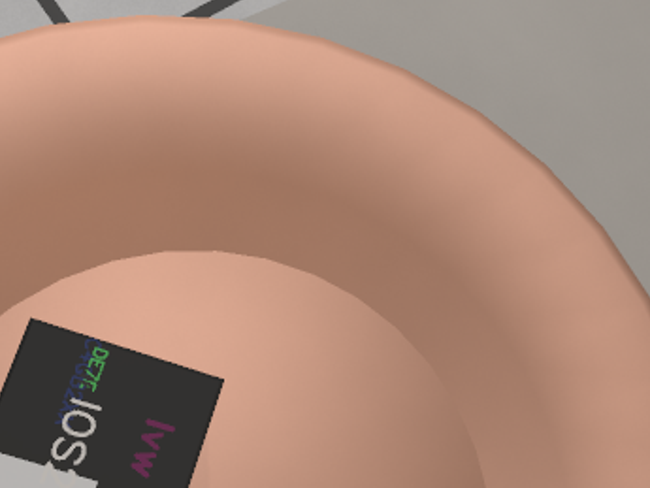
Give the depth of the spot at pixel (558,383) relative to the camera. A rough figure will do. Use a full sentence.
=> Seen from the camera, the spot at pixel (558,383) lies at a depth of 26 cm.
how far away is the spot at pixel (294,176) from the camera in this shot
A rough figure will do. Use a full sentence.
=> The distance from the camera to the spot at pixel (294,176) is 26 cm.
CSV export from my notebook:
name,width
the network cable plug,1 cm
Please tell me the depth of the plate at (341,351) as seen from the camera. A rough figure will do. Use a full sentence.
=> The camera is separated from the plate at (341,351) by 26 cm.
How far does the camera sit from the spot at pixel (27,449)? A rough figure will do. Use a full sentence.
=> The spot at pixel (27,449) sits 20 cm from the camera.
